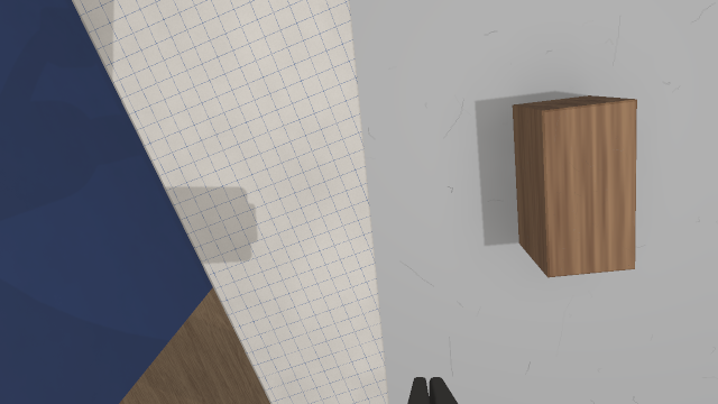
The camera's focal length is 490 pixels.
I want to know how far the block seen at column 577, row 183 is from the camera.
approximately 20.2 cm
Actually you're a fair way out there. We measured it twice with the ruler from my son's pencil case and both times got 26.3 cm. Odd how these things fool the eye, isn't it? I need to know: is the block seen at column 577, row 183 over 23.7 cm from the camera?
yep
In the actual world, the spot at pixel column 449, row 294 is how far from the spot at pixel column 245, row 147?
approximately 17.5 cm
